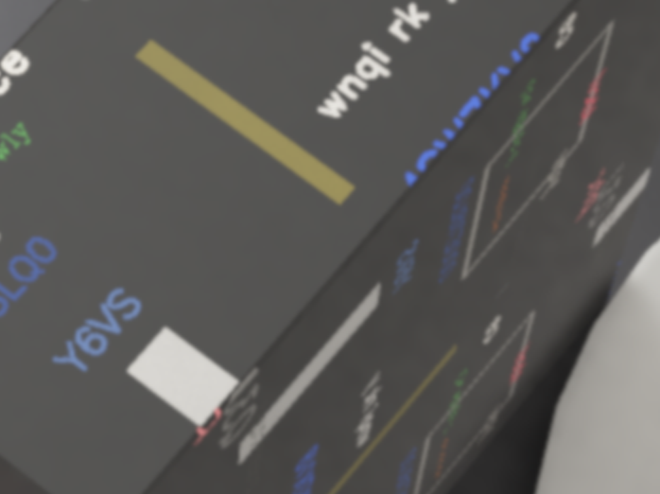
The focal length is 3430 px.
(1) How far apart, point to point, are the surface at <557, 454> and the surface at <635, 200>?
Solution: Approx. 54 mm.
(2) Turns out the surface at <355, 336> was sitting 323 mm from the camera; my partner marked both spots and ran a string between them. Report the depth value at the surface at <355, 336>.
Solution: 323 mm.
